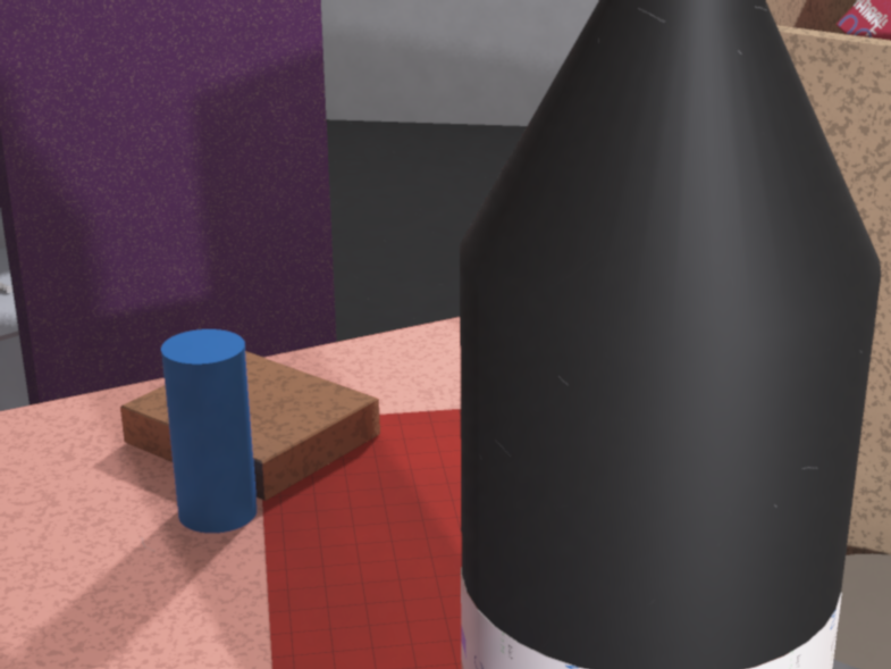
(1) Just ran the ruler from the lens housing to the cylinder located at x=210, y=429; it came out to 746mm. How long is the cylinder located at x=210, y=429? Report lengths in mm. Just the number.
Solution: 100
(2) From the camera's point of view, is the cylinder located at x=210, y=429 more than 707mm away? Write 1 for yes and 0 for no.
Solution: 1
